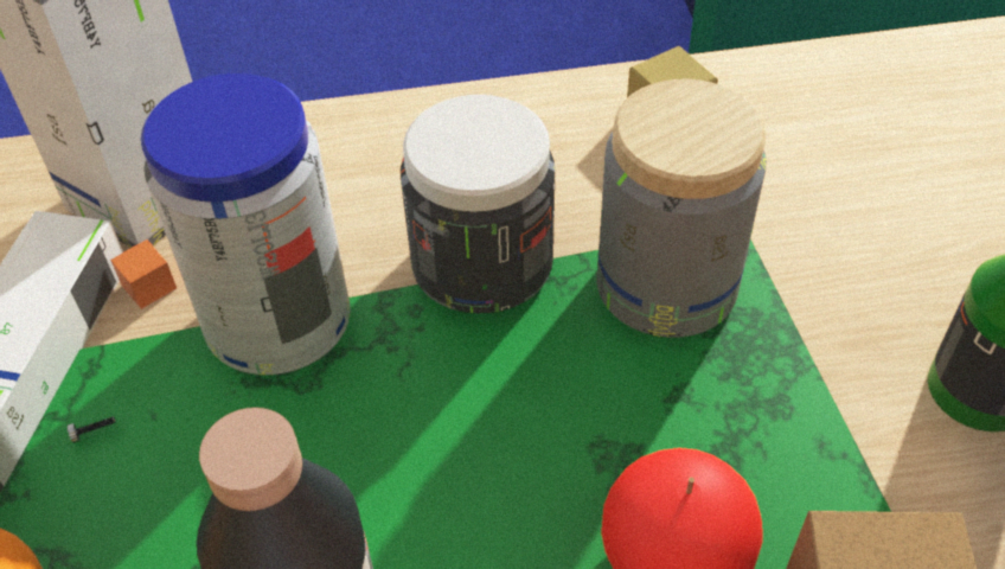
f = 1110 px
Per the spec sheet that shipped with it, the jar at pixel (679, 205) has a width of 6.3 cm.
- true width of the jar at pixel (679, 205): 6.3 cm.
